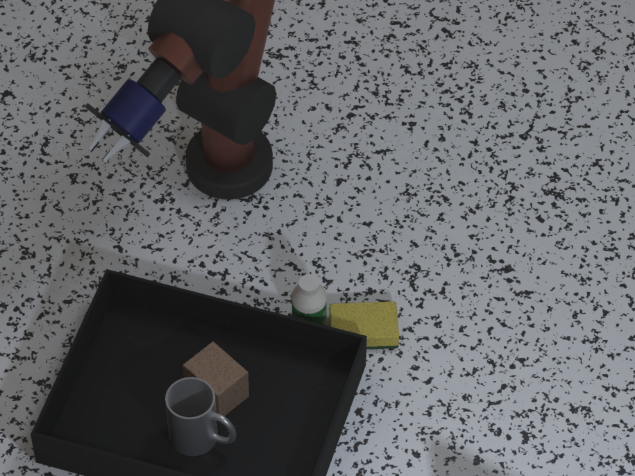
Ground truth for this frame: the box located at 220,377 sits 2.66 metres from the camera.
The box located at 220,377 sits 2.66 metres from the camera.
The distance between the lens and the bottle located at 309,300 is 2.71 metres.
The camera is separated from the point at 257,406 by 2.7 metres.
